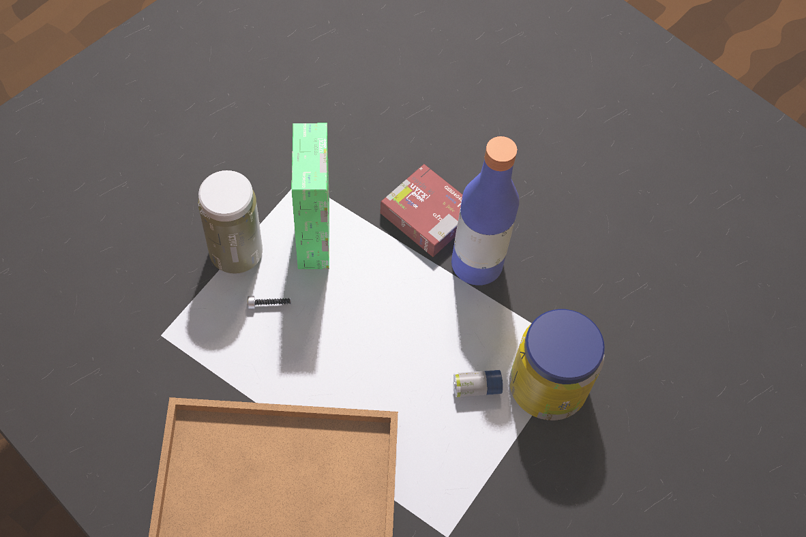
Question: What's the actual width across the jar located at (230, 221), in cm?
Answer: 6.1cm

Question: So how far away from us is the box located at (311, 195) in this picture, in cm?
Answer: 114cm

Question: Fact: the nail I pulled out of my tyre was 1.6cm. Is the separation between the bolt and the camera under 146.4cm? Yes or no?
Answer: yes

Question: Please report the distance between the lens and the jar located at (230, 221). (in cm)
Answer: 117.9cm

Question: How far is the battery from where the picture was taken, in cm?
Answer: 118.3cm

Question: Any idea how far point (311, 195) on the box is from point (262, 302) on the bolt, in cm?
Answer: 16.8cm

